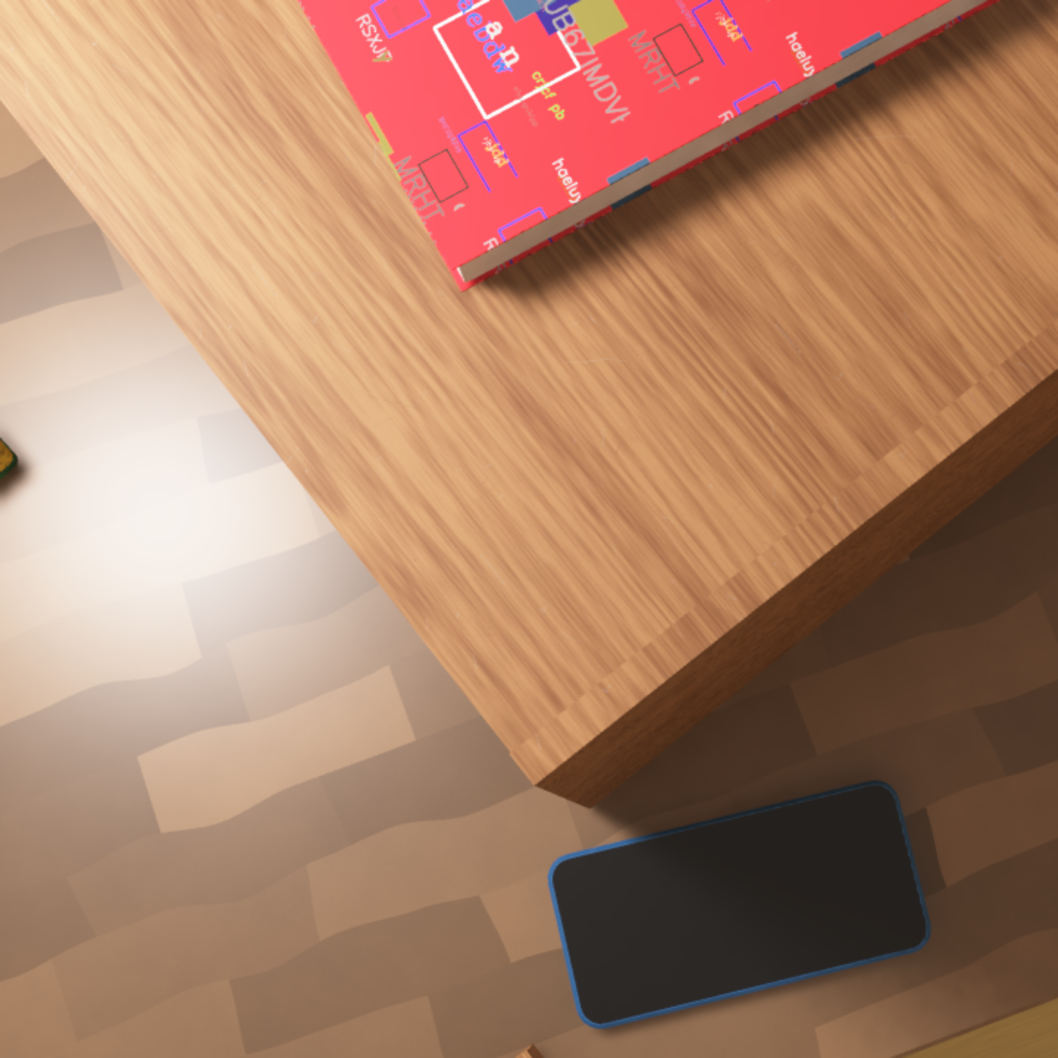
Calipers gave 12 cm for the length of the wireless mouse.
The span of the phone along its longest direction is 14.5 cm.
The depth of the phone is 83.5 cm.
